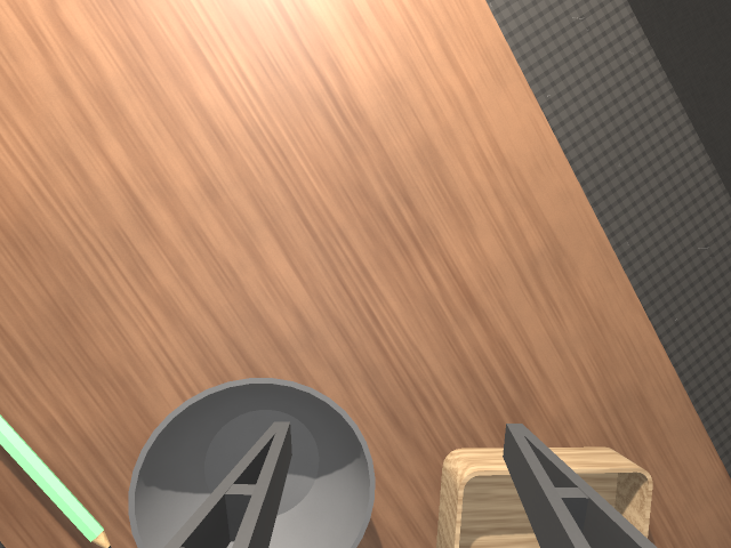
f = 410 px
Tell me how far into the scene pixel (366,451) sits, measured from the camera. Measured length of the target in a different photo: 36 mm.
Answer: Approx. 226 mm
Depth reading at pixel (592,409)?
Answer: Approx. 289 mm
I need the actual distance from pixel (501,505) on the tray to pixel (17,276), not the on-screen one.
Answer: Approx. 330 mm
